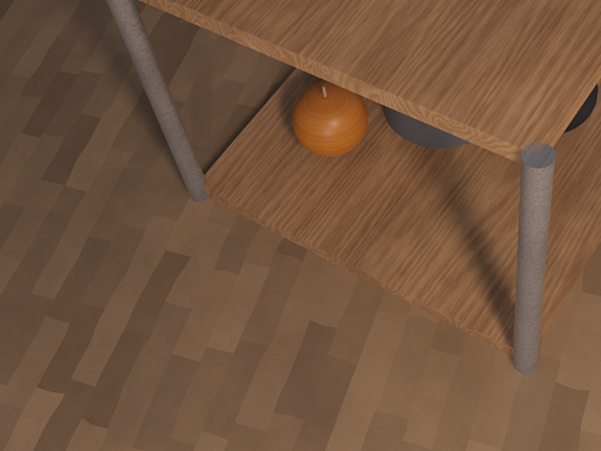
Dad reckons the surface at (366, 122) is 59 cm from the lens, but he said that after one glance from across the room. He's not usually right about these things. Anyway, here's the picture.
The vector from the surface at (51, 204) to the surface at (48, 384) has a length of 17.5 cm.
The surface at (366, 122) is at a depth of 81.5 cm.
